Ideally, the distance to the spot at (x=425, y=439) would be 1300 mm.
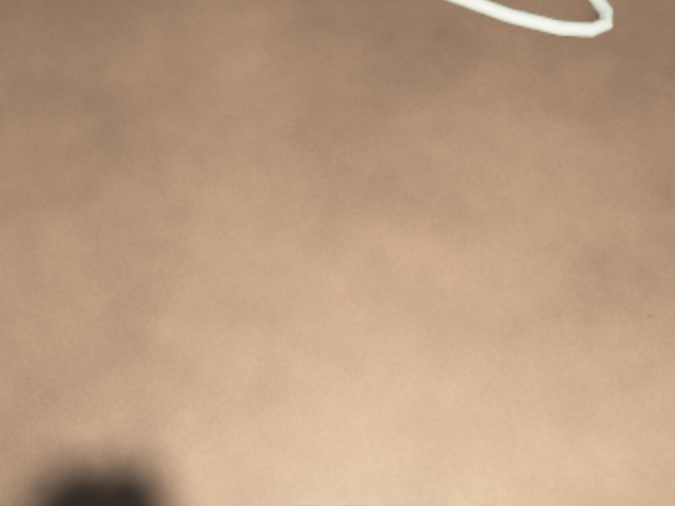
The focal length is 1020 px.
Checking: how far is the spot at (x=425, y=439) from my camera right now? Approximately 273 mm.
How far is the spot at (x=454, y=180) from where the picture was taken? 309 mm from the camera.
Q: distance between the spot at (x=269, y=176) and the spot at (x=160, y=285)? roughly 48 mm
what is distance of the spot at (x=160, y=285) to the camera Around 286 mm.
